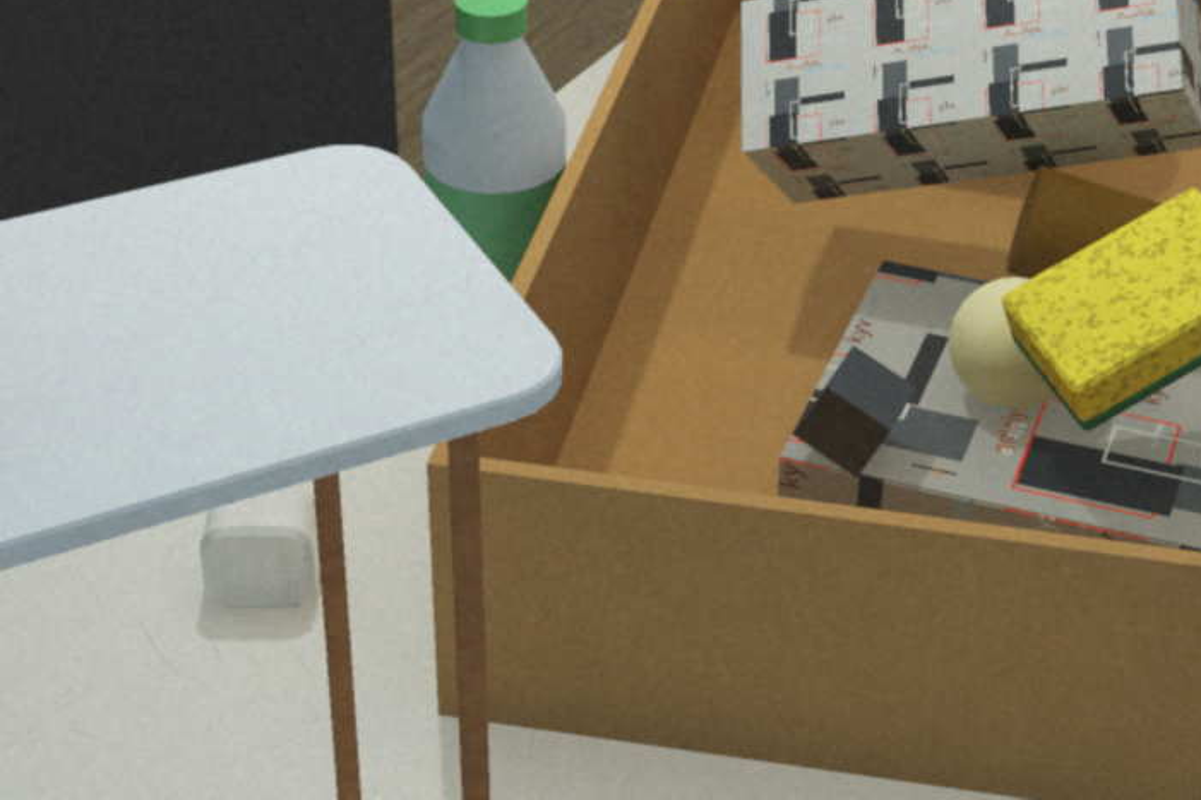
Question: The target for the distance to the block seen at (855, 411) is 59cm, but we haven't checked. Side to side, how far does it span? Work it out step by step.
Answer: Depth ≈ 104.4 cm
Edges: (823, 389), (888, 433)
Size in pixels = sqrt((888 - 823)^2 + (433 - 389)^2) = 78 px
Focal length ≈ 2560 px
Real size = depth * size in pixels / focal length = 104.4 * 78 / 2560 = 3.2 cm
